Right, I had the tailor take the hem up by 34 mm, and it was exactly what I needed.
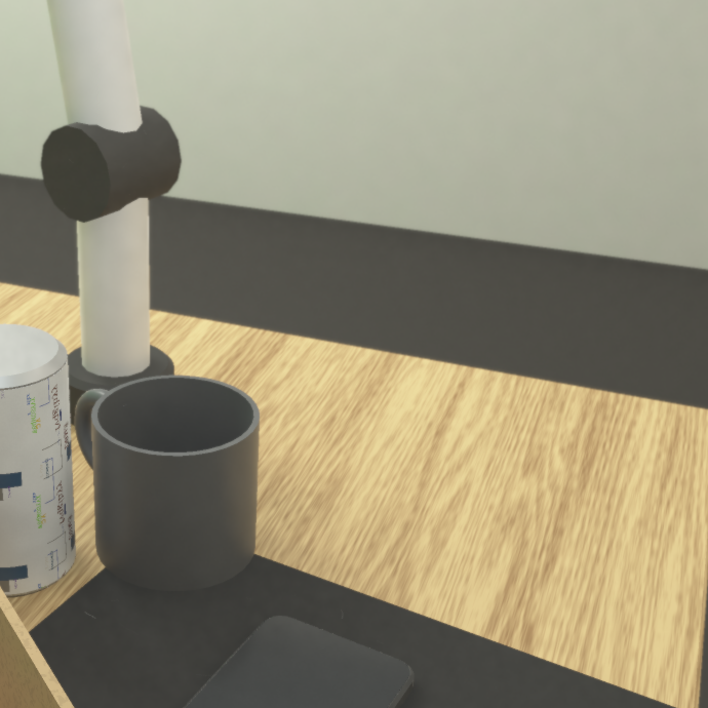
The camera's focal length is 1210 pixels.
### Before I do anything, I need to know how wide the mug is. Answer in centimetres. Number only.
8.1

